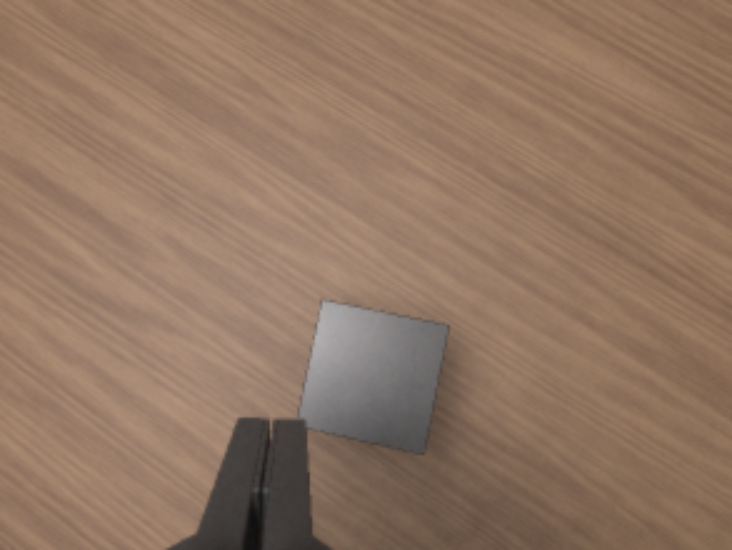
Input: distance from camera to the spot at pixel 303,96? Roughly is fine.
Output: It's 11in away.
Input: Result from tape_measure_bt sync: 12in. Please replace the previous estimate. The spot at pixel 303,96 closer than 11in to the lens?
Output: No.
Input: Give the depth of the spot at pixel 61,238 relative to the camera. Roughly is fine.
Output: The depth is 12in.
